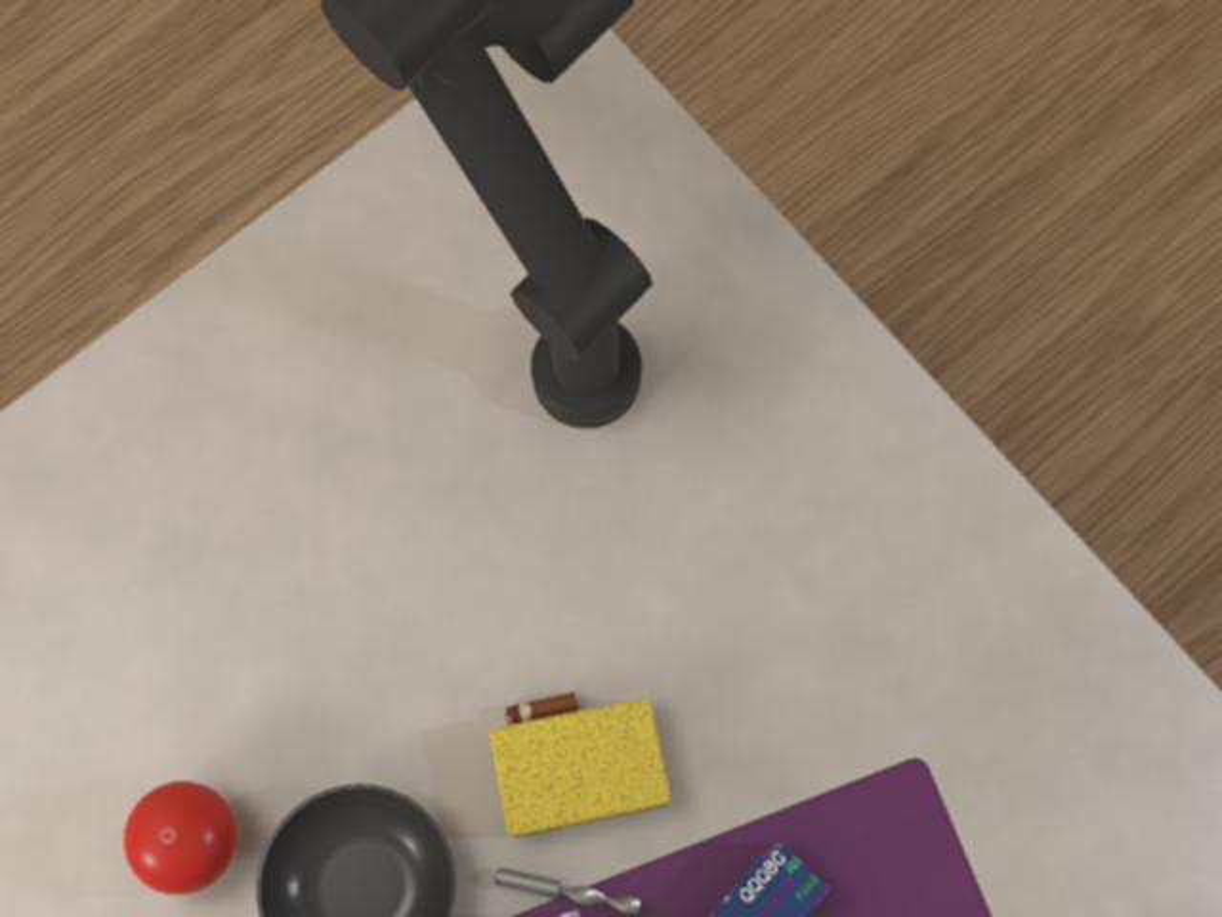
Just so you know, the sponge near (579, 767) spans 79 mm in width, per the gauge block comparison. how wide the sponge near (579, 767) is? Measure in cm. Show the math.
True span ~ 7.9 cm (given)
So the width is 7.9 cm.
